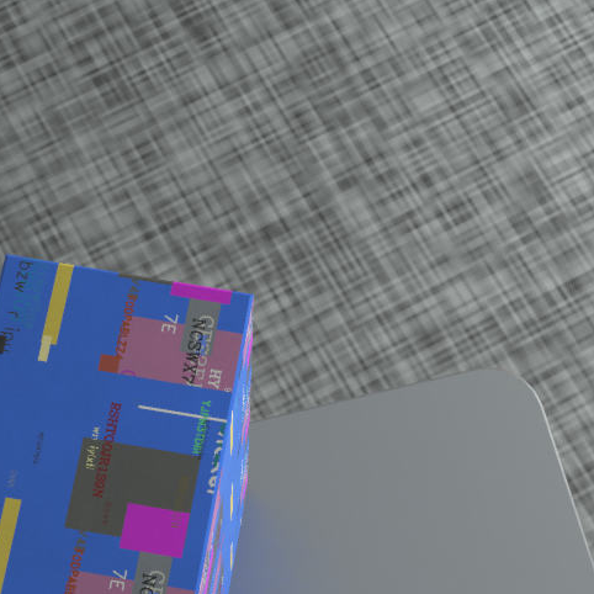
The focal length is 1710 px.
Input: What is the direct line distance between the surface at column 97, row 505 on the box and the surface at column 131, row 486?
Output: 0.4 inches
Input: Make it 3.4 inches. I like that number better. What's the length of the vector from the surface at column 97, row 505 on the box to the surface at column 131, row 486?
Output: 0.4 inches
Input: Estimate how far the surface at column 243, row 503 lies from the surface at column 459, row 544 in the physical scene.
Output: 2.9 inches
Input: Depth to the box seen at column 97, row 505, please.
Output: 15.5 inches
